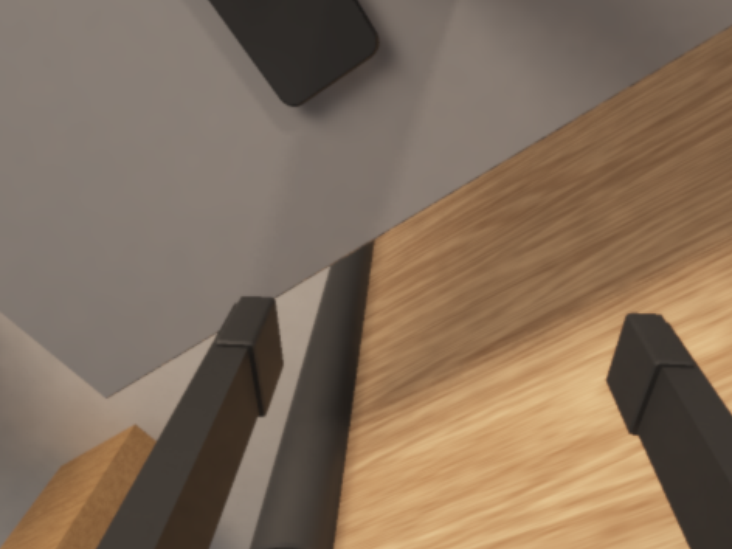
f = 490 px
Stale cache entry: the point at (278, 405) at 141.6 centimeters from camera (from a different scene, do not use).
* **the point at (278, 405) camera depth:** 163.3 centimeters
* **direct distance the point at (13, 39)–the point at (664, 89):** 99.4 centimeters
